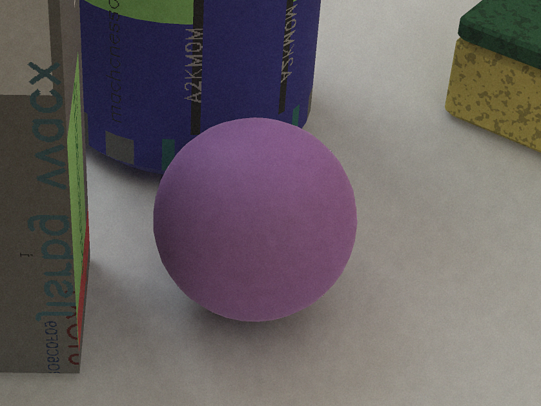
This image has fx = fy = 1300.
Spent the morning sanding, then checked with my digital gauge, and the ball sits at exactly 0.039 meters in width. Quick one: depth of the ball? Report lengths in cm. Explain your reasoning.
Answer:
Actual size ≈ 3.9 cm, as given
Endpoints: (183, 291), (327, 147)
Size in the image = √((327 - 183)² + (291 - 147)²) = 204 px
Distance from the camera = focal length · actual size / size in the image = 1300 · 3.9 / 204 = 24.9 cm
